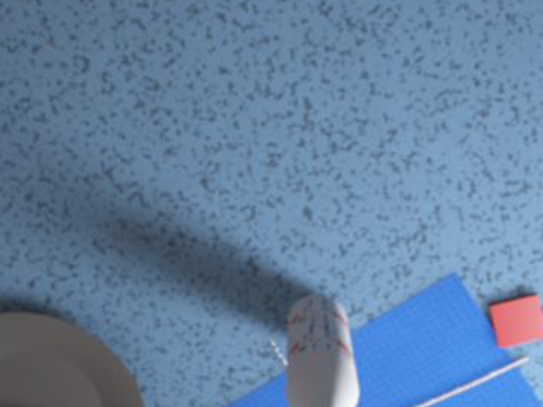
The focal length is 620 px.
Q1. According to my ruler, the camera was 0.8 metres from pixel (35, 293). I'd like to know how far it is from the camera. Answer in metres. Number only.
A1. 0.8

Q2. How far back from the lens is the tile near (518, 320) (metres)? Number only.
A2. 0.77

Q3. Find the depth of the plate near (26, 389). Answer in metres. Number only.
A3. 0.831

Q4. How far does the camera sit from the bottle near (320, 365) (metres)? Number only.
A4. 0.621

